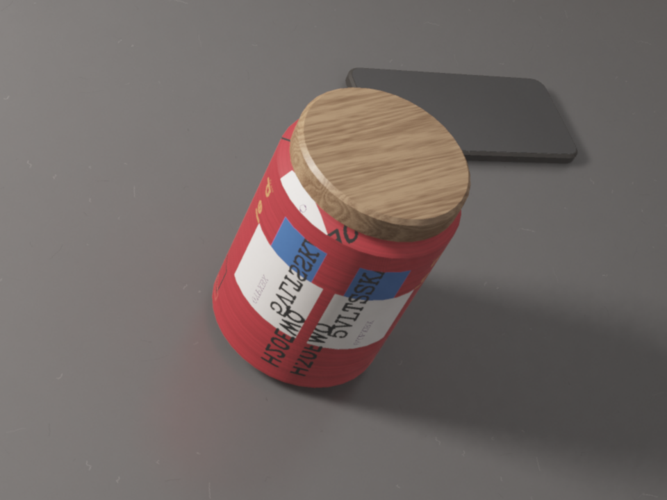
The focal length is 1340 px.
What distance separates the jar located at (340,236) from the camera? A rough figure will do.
0.58 metres or so.
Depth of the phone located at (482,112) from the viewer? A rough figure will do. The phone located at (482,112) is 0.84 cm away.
That 0.84 cm doesn't fit this picture. I'd estimate 0.84 metres.
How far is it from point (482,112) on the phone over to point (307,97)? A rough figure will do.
0.11 metres or so.
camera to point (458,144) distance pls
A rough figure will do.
0.81 metres, roughly.
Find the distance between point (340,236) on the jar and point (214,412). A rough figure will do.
0.11 metres or so.
